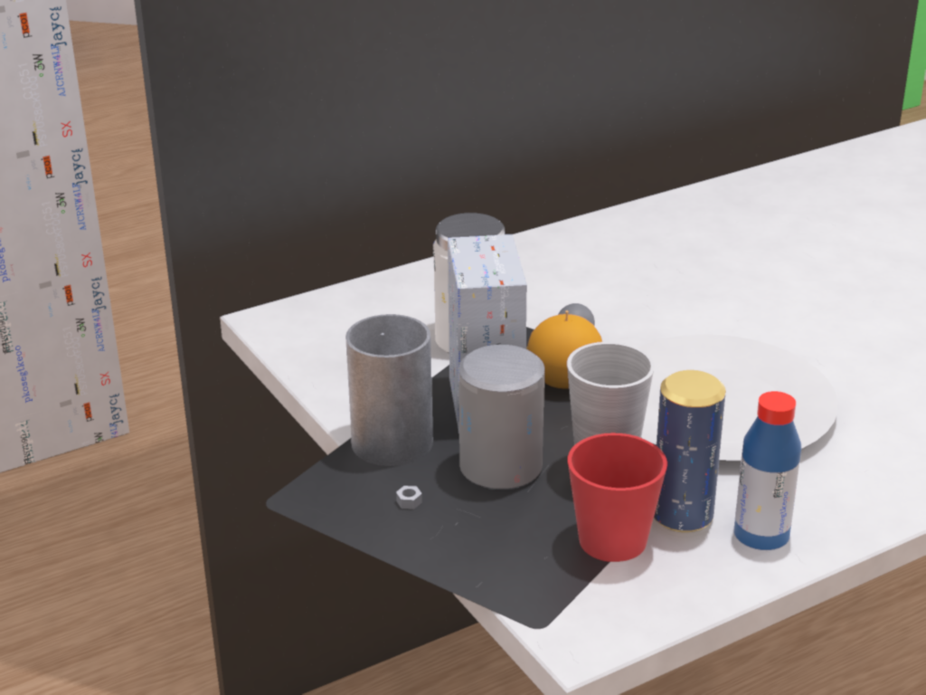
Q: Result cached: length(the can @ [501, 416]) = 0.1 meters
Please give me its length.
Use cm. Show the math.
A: Real size = 10.0 cm (from the question)
So the length is 10.0 cm.
